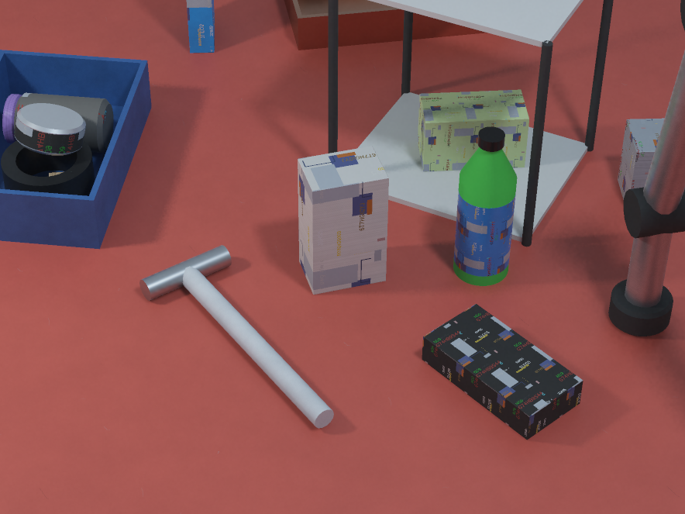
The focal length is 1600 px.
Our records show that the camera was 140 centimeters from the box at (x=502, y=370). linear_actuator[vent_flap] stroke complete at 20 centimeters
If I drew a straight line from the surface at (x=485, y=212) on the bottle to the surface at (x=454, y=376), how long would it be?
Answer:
I get 16 centimeters.
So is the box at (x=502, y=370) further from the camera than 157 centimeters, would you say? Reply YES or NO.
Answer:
NO
